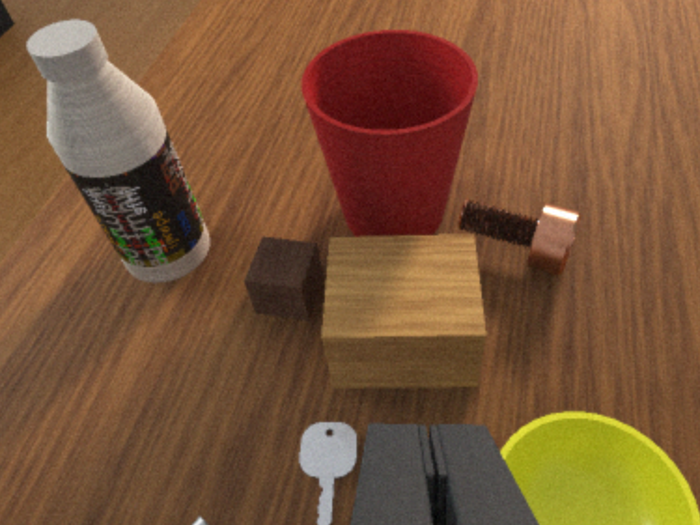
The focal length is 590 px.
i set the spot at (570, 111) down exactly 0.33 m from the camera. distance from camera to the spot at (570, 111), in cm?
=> 33 cm.
